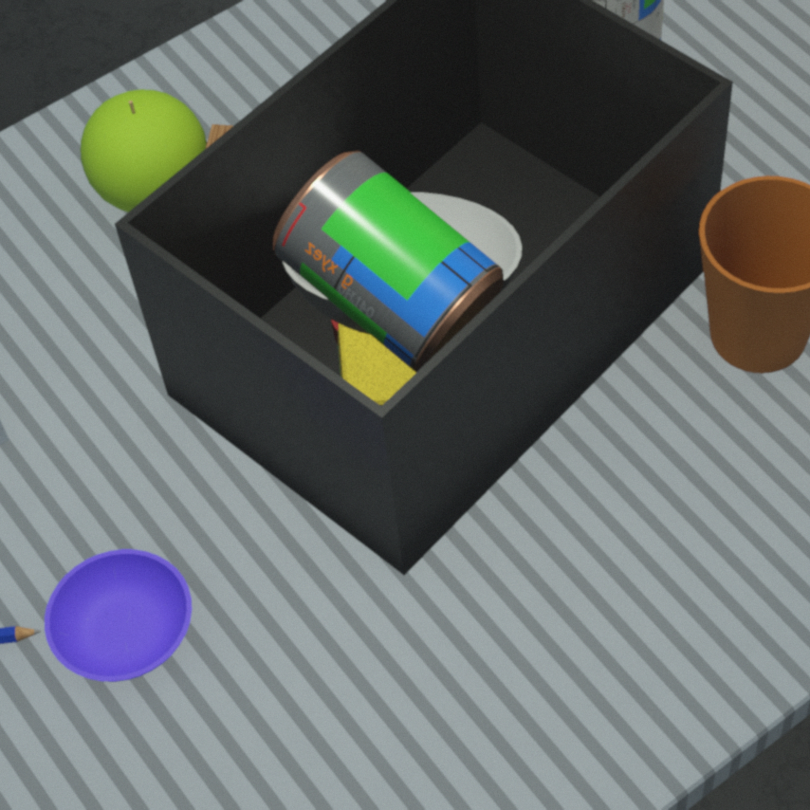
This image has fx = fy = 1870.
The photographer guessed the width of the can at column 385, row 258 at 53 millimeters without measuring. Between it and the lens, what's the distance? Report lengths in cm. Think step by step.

Physical size ≈ 7.3 cm
Edge pixels: (342, 310), (428, 207)
Apparent size = √((428 − 342)² + (310 − 207)²) = 134 px
Distance from the camera = focal length × physical size / apparent size = 1870 × 7.3 / 134 = 101.9 cm
